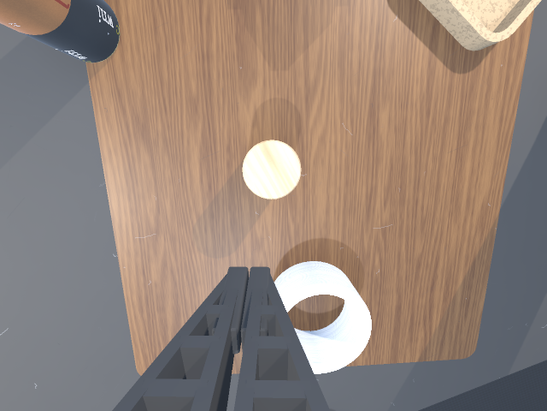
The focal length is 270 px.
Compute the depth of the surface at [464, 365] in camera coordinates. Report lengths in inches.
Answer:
~13.1 inches.
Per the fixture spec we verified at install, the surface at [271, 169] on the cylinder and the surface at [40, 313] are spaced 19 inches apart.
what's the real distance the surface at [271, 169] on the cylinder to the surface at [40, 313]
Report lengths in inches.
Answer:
19 inches.
